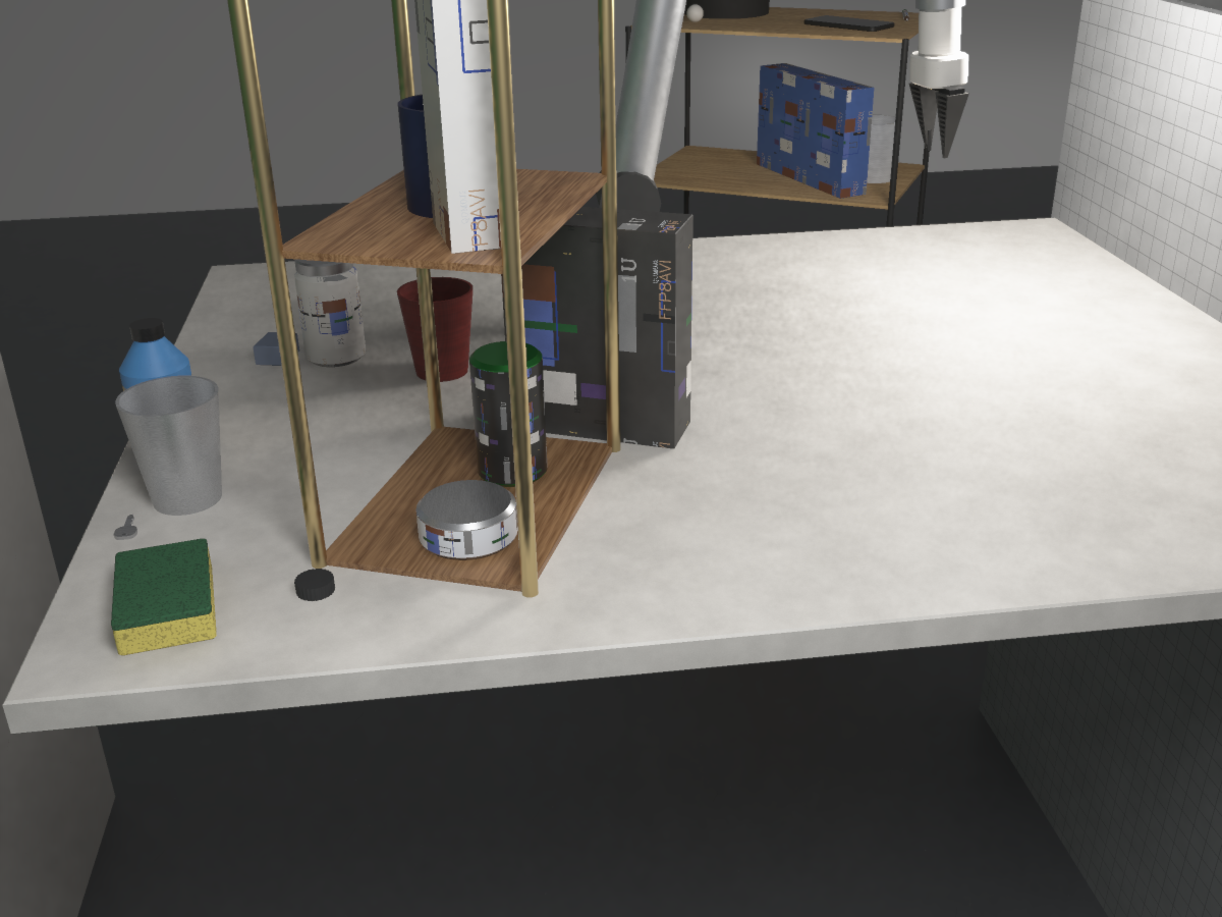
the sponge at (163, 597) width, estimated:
7.5 cm
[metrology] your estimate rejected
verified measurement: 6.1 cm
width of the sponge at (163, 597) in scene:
6.1 cm
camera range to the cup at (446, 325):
110.4 cm
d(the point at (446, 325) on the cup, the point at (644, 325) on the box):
22.1 cm
